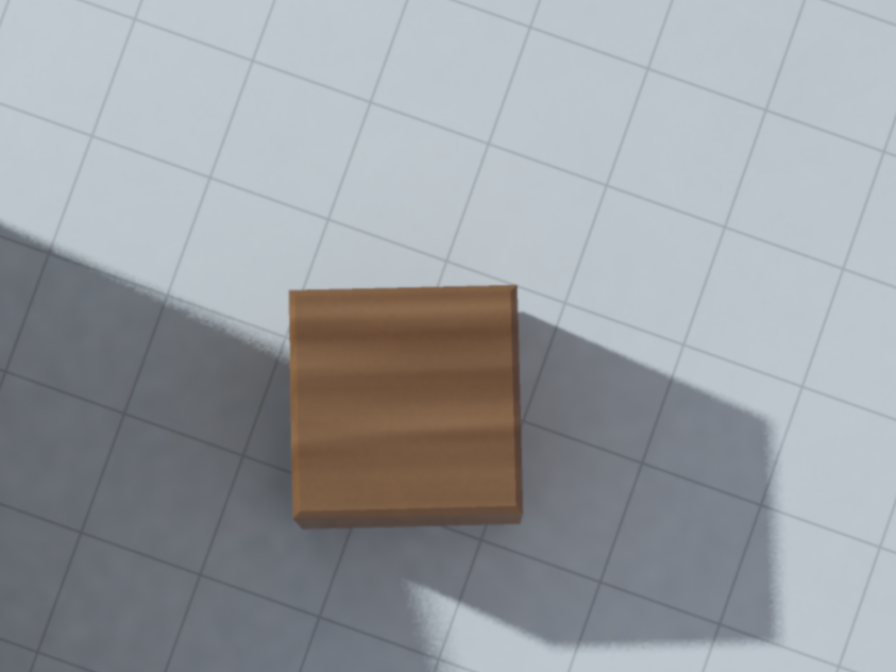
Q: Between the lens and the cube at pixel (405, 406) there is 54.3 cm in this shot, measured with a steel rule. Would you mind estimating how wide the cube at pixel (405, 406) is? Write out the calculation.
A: Distance from the camera = 54.3 cm (given)
Edge pixels: (291, 409), (519, 404)
Size in the image = sqrt((519 - 291)^2 + (409 - 404)^2) = 228 px
Focal length ≈ 3860 px
Actual size = distance from the camera * size in the image / focal length = 54.3 * 228 / 3860 = 3.2 cm
